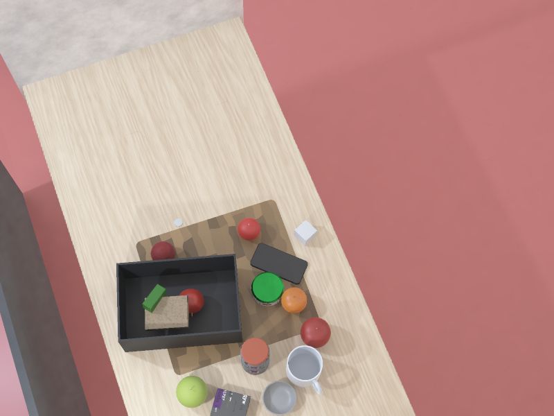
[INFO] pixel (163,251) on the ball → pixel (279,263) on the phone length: 1 foot
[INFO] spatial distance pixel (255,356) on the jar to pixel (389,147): 4 feet
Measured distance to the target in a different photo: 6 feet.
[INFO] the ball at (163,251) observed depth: 7 feet
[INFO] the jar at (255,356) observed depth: 7 feet
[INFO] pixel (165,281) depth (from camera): 8 feet
